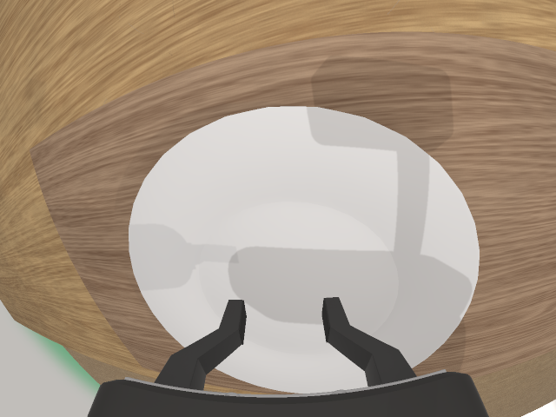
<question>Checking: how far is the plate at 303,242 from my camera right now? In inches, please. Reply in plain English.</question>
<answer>I'd say 6.5 inches.</answer>
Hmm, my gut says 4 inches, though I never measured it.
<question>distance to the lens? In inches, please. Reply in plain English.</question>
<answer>I'd say 6.5 inches.</answer>
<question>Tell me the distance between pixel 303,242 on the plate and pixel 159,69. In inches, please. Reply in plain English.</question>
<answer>They're about 5.7 inches apart.</answer>
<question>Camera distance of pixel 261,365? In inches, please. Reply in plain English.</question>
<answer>8.7 inches.</answer>
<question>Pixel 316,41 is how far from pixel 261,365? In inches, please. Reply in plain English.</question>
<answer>Approximately 10.5 inches.</answer>
